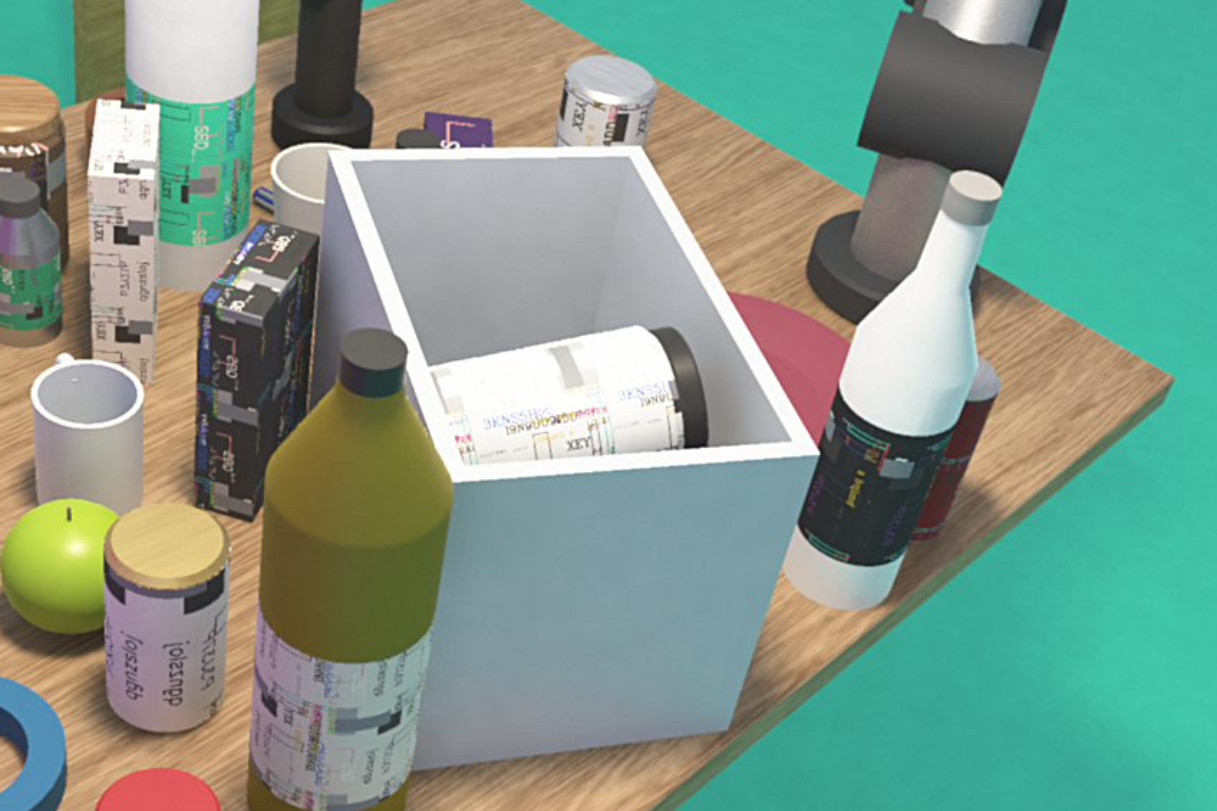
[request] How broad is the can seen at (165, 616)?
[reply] roughly 64 mm
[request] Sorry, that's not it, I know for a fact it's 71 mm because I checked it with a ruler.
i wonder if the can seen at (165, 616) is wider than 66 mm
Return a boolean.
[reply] true
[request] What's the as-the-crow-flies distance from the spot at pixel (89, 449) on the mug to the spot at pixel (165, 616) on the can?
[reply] 200 mm
